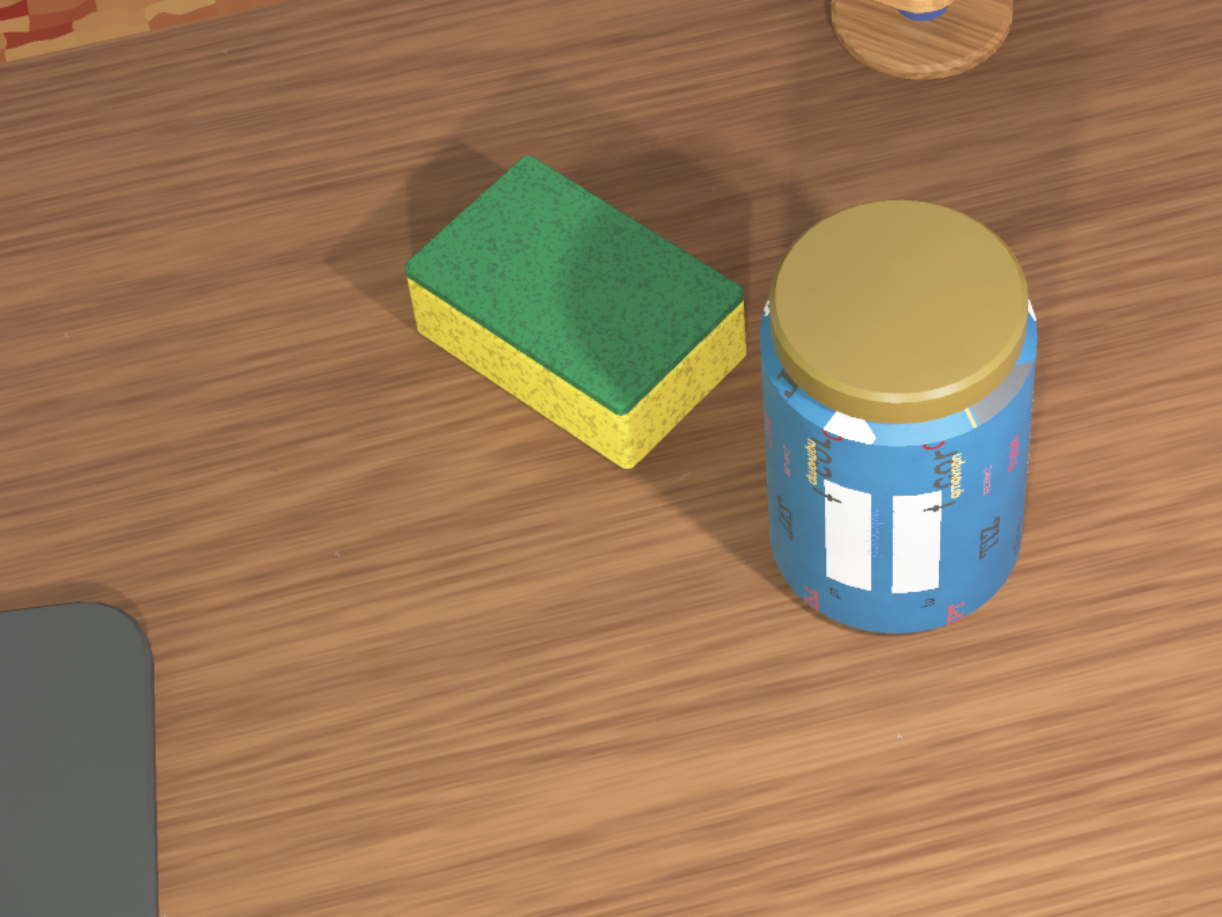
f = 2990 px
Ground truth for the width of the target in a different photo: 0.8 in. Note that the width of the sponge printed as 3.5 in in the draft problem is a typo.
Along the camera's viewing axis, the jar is 36.3 in out.
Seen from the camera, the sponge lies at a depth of 41.9 in.
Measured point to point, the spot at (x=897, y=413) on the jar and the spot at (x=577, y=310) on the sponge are 7.1 in apart.
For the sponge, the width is 3 in.
